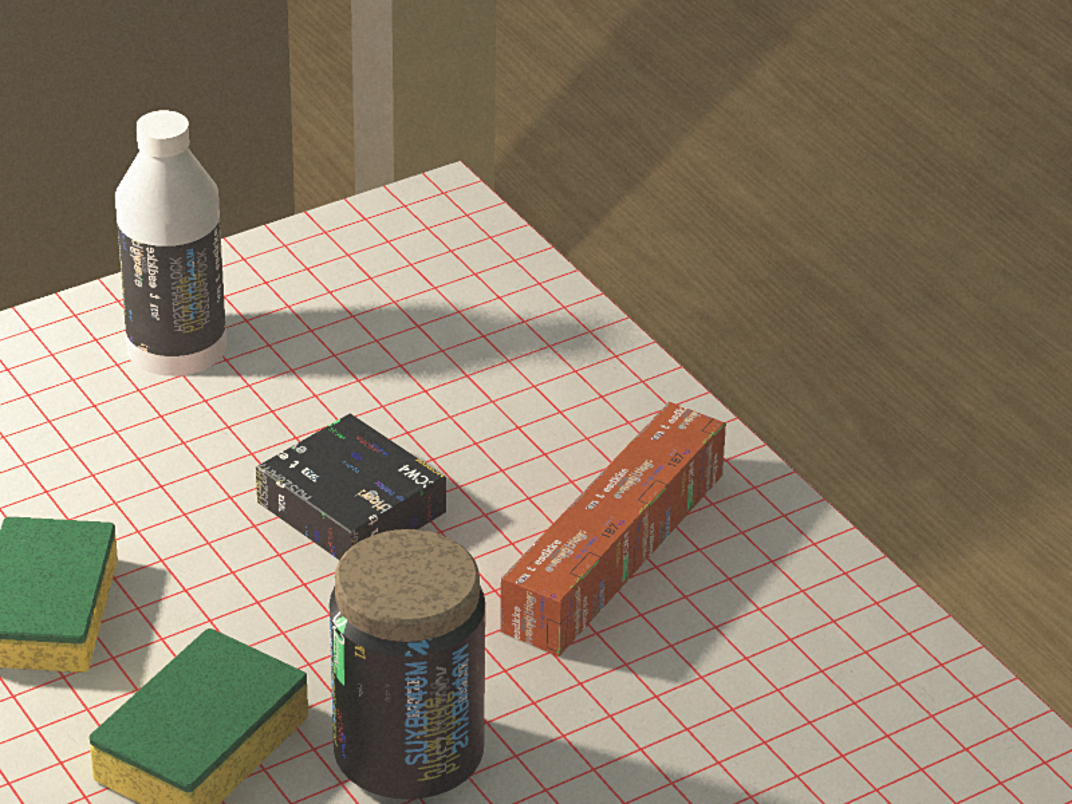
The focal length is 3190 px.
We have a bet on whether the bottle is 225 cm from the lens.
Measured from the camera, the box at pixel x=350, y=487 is 181 cm away.
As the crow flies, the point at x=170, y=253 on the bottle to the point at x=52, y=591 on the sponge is 24 cm.
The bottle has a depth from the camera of 187 cm.
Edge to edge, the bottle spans 6 cm.
